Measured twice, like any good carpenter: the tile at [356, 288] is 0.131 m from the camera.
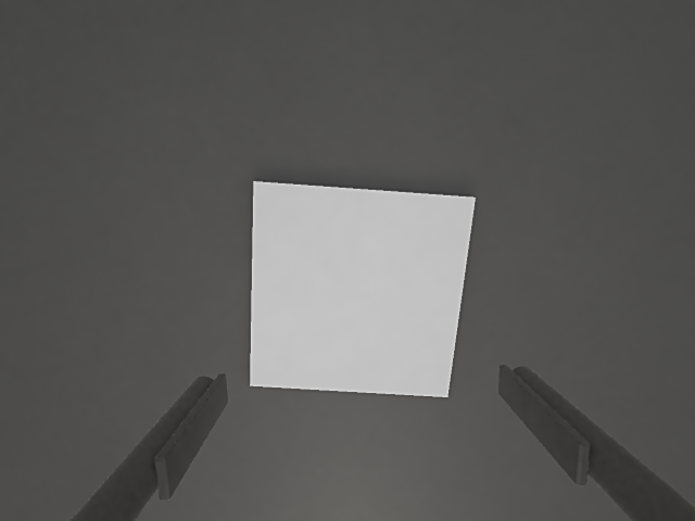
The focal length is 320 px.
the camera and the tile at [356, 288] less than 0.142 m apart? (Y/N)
Y
